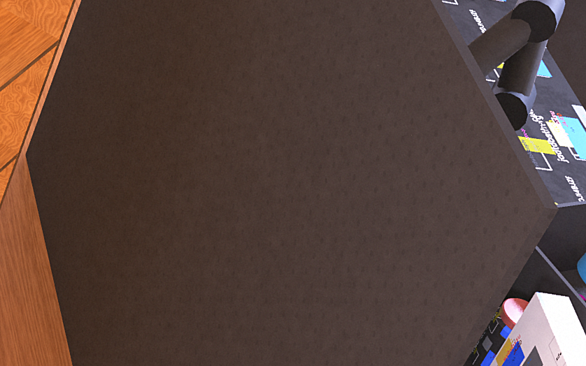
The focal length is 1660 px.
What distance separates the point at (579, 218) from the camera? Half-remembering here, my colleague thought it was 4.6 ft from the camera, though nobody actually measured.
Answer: about 9.1 ft
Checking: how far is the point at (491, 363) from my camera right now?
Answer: about 8.4 ft
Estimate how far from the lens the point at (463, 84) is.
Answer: about 7.2 ft
